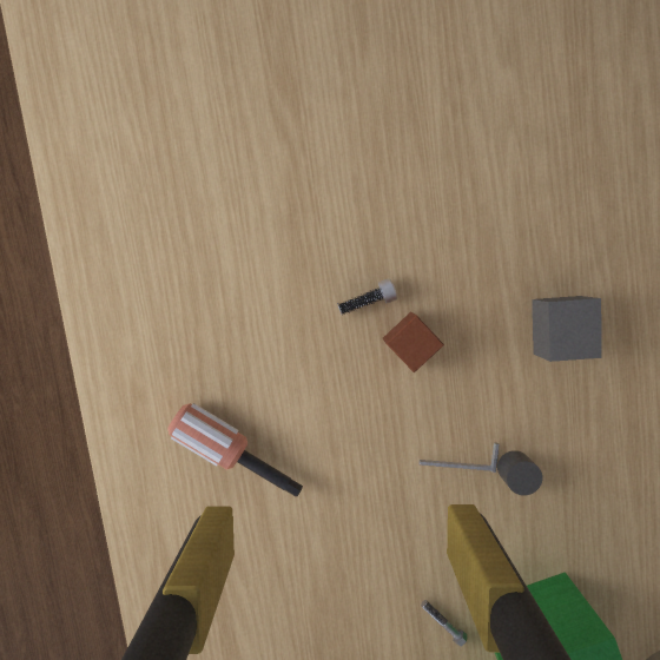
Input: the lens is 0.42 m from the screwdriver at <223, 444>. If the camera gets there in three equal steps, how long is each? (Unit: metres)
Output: 0.14 m
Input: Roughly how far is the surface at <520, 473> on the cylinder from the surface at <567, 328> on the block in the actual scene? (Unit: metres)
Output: around 0.125 m
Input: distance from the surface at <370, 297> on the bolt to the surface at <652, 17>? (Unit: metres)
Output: around 0.312 m
